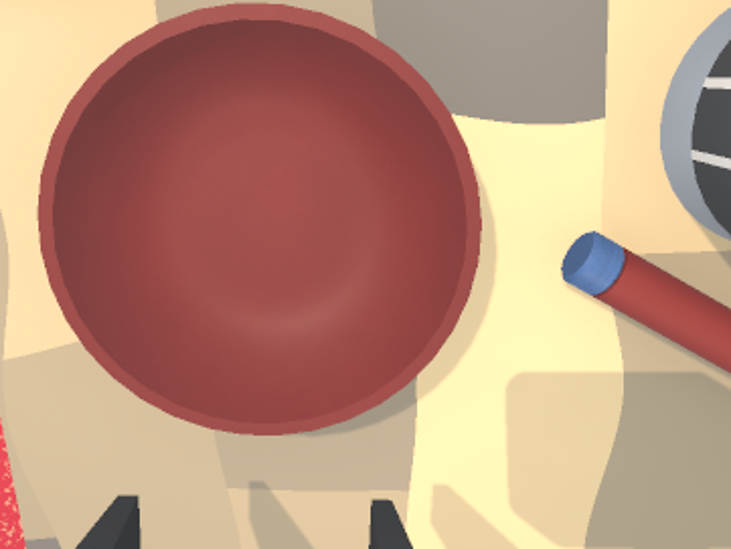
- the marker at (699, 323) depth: 16.4 cm
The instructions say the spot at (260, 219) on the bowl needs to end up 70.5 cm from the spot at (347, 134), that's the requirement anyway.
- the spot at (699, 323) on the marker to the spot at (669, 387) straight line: 2.7 cm
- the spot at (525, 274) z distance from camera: 17.3 cm
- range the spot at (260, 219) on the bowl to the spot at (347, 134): 2.8 cm
